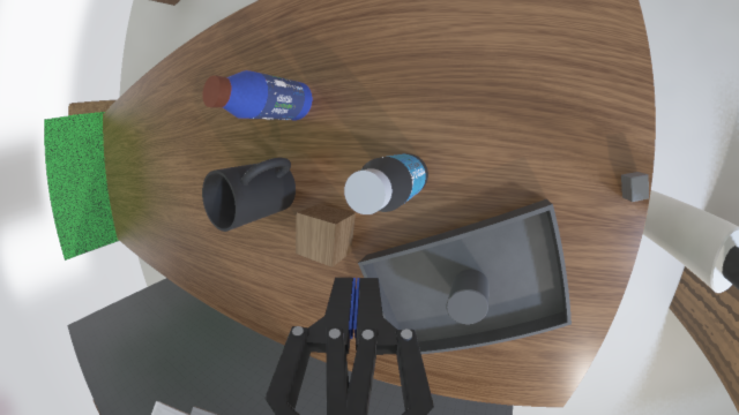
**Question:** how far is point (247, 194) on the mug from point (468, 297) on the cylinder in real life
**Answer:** 0.25 metres or so.

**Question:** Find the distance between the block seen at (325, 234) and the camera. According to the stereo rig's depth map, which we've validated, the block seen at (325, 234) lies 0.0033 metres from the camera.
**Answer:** It looks closer to 0.28 metres, so I'd double-check that 0.0033 metres.

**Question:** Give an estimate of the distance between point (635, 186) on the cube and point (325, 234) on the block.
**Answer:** About 0.32 metres, straight-line.

